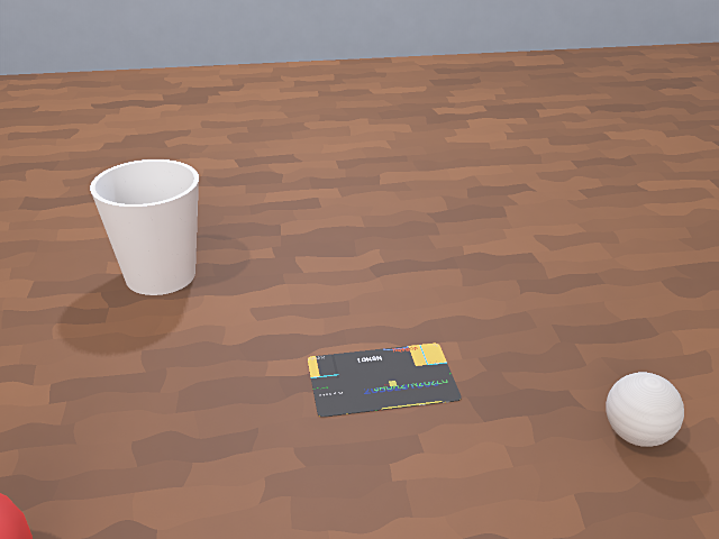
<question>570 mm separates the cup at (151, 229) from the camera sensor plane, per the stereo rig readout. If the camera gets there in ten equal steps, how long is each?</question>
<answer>57 mm</answer>
